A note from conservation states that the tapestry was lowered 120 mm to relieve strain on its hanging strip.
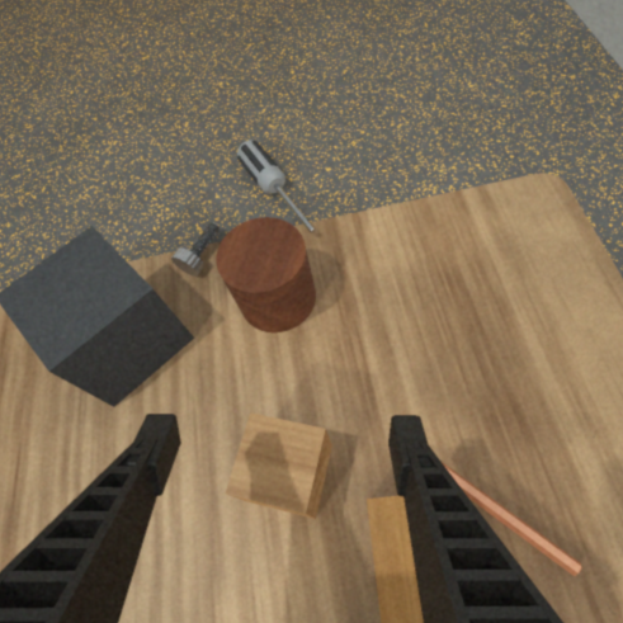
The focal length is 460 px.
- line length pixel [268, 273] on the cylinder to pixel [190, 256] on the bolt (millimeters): 74
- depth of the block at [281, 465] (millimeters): 202
